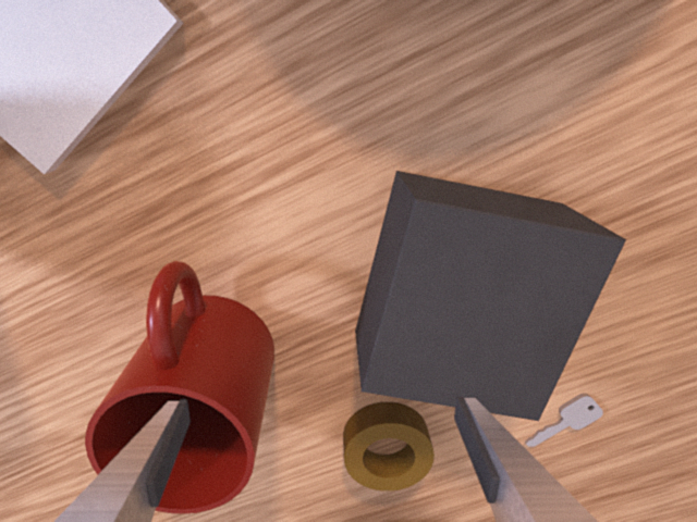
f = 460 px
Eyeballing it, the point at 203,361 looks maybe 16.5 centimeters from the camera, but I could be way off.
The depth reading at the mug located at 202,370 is 19.3 centimeters.
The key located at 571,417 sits 29.1 centimeters from the camera.
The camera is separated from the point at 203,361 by 19.9 centimeters.
